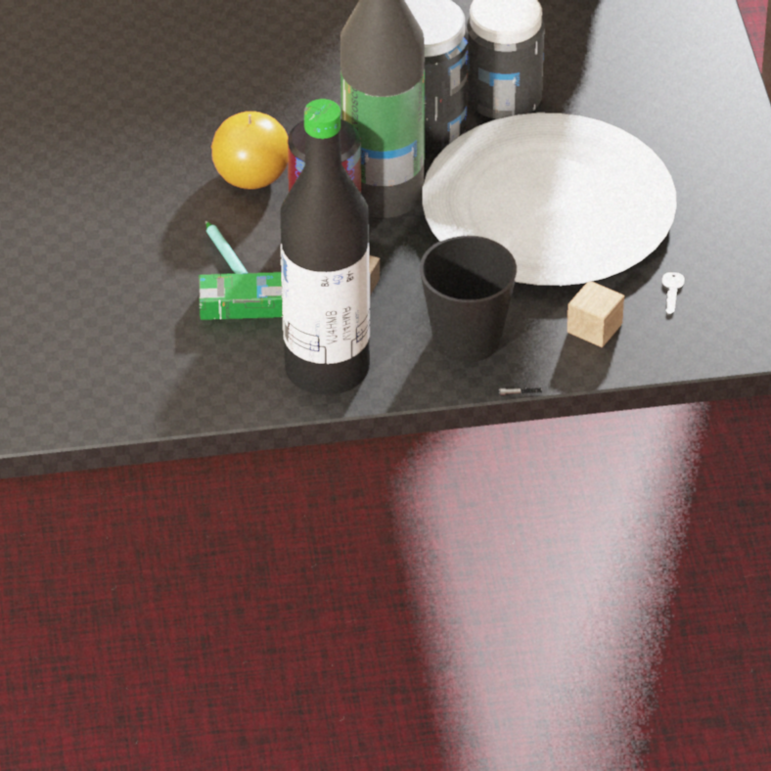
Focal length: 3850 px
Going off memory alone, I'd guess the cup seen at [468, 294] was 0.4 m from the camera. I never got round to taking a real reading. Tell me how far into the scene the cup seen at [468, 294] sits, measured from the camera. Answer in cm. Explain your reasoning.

Real size: about 11.2 cm
Edges: (447, 357), (476, 236)
Size in the image = sqrt((476 - 447)^2 + (357 - 236)^2) = 124 px
Distance from the camera = focal length * real size / size in the image = 3850 * 11.2 / 124 = 347.7 cm
